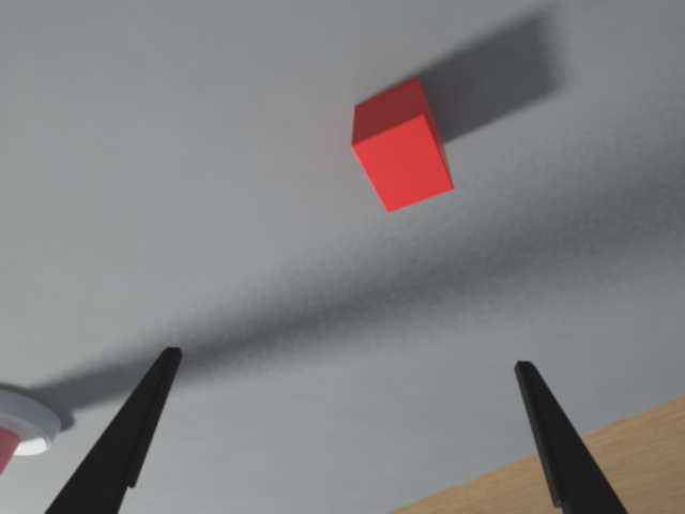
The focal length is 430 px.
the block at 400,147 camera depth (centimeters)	15.5
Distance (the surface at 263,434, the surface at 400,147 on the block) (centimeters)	32.6
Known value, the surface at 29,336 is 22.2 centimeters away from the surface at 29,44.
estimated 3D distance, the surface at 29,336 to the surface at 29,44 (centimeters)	22.2
